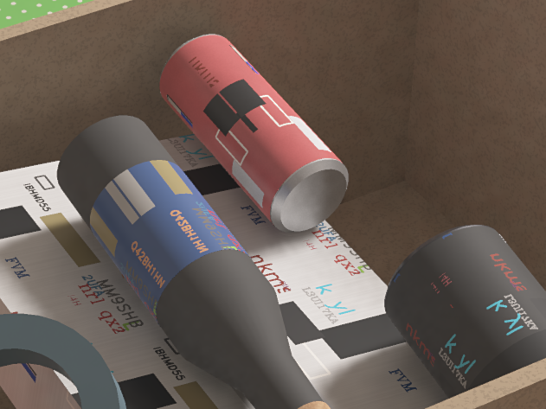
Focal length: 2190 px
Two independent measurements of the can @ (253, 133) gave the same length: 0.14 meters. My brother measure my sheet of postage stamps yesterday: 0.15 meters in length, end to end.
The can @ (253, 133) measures 0.05 meters across.
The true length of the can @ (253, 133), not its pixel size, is 0.14 meters.
